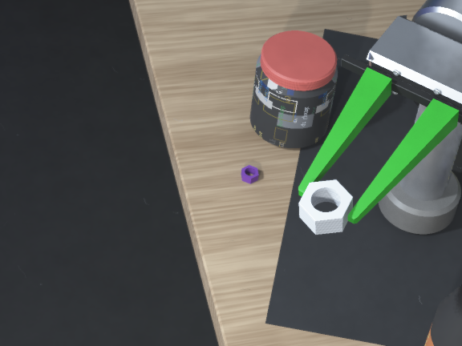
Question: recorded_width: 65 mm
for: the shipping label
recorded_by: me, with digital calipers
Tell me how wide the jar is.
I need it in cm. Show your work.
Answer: Distance ≈ 122.2 cm
Opposite edges: (254, 83), (334, 95)
Size in the image = √((334 − 254)² + (95 − 83)²) = 81 px
Focal length ≈ 1220 px
True size = distance × size in the image / focal length = 122.2 × 81 / 1220 = 8.1 cm
